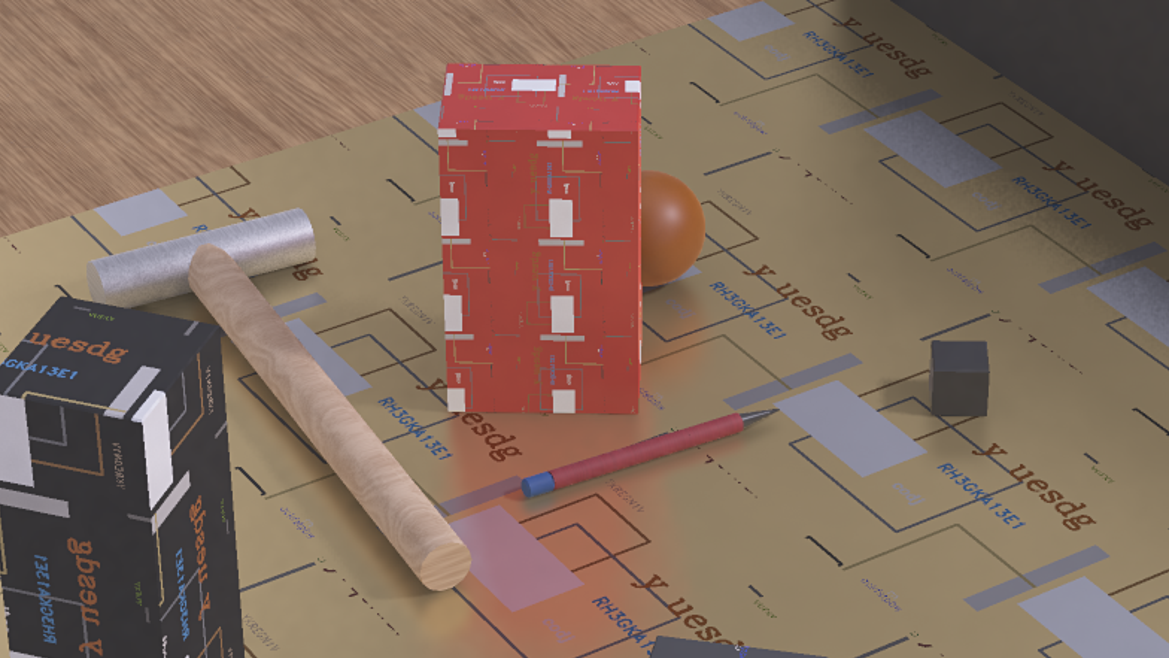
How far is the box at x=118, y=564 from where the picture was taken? Around 146 cm.
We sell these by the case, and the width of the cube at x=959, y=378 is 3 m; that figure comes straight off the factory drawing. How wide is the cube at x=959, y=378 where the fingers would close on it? Roughly 3 cm. The 3 m figure must have the wrong number or unit.
